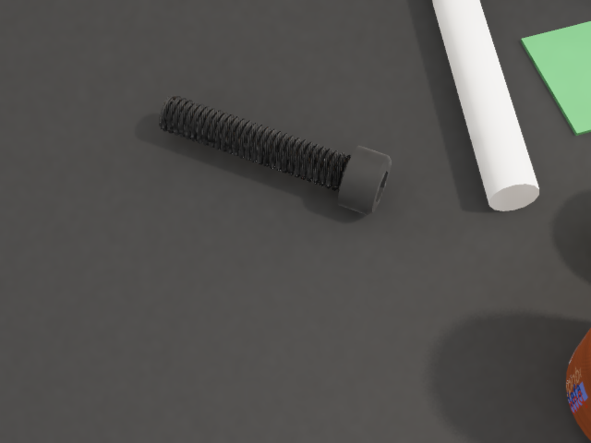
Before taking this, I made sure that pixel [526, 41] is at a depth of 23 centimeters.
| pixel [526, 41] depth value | 23 centimeters |
